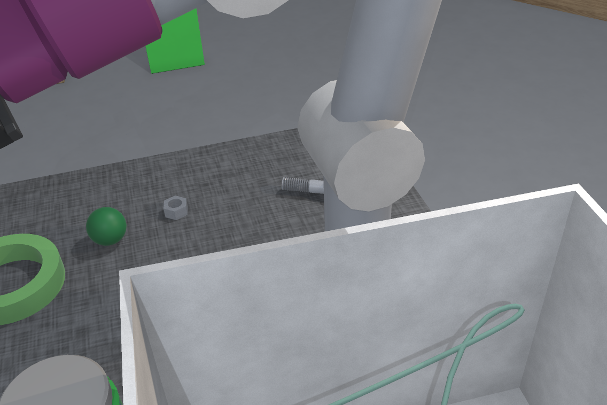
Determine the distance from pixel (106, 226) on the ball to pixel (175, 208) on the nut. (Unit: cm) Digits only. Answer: 8.5
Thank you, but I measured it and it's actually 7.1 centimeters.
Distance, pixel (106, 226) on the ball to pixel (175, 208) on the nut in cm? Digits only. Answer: 7.1
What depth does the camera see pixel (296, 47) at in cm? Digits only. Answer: 210.7
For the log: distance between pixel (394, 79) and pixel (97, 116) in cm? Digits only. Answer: 157.1
